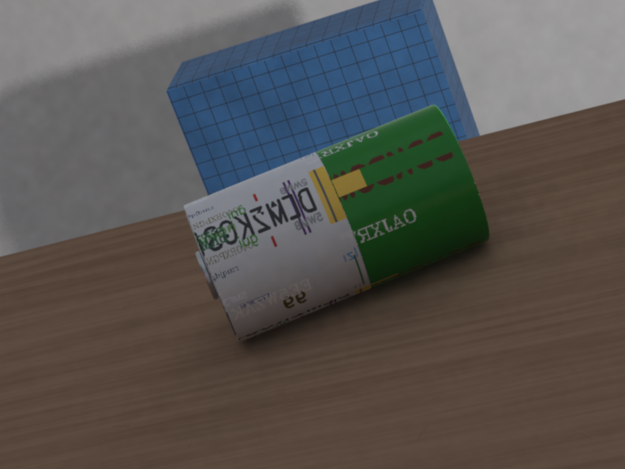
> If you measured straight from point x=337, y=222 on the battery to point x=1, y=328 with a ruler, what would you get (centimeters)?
~12.1 centimetres
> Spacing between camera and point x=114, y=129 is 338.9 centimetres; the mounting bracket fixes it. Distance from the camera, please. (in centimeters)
338.9 centimetres
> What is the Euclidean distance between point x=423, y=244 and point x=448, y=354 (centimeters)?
~3.9 centimetres
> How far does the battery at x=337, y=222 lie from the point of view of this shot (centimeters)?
~43.7 centimetres
